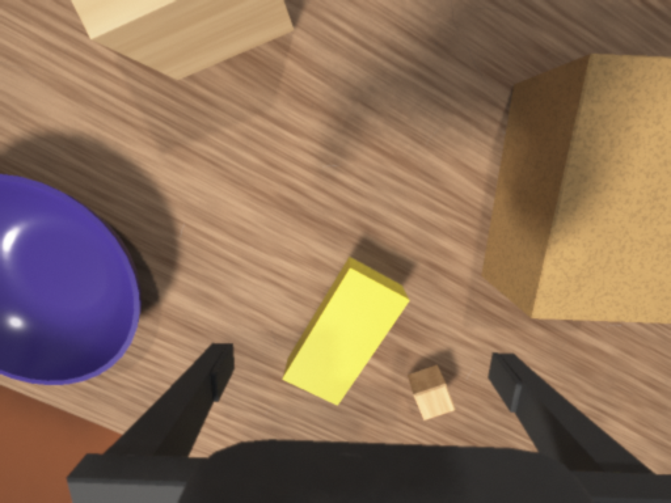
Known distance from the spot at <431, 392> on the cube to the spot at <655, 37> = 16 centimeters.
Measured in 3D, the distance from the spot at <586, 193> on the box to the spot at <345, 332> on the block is 9 centimeters.
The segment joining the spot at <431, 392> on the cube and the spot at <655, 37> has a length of 16 centimeters.
